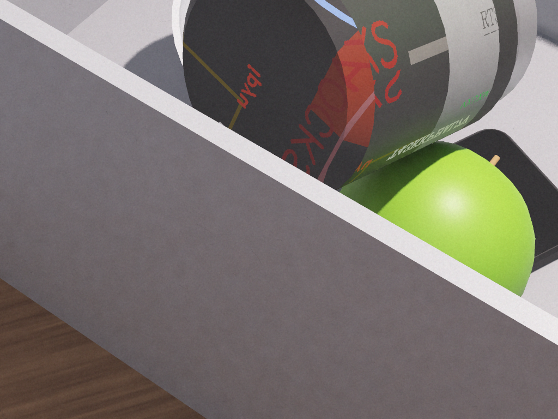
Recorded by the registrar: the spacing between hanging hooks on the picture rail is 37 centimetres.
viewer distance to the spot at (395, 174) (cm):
50
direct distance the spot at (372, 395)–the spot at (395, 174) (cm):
9
